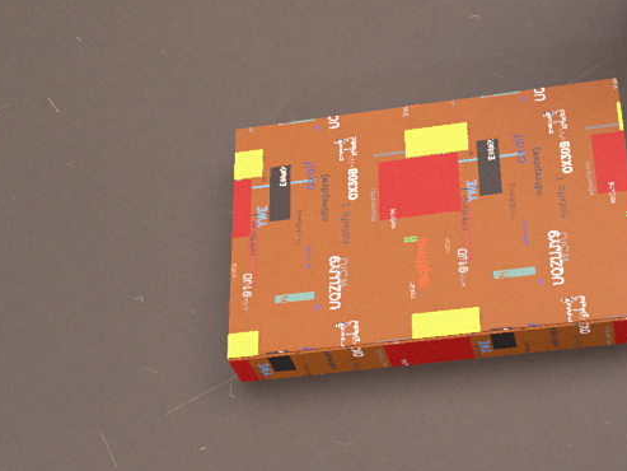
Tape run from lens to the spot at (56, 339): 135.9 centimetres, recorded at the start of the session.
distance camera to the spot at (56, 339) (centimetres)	135.9
